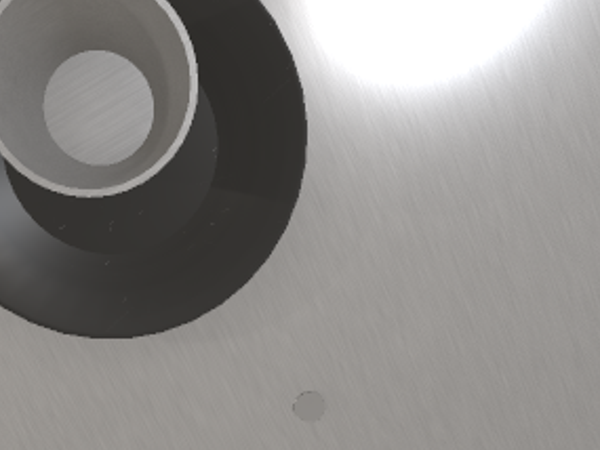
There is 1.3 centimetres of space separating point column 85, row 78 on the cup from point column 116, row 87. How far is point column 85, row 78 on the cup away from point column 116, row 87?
1.3 centimetres.
